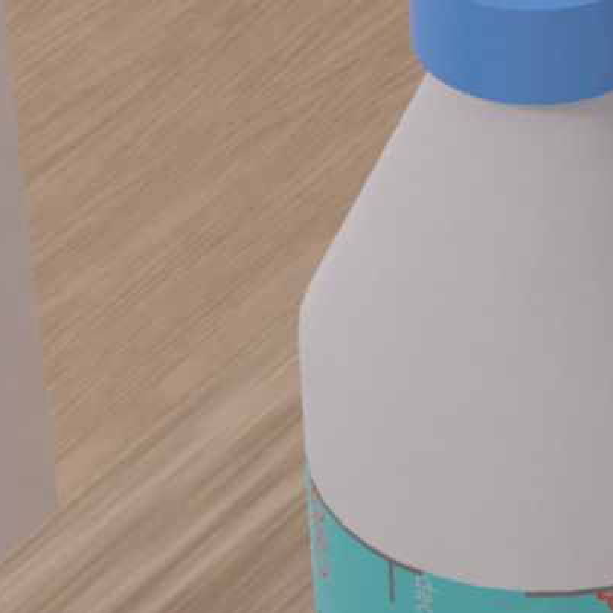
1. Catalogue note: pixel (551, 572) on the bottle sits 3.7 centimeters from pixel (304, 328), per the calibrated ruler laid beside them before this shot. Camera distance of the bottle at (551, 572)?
about 45.9 centimeters
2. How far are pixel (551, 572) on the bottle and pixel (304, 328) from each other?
3.7 centimeters
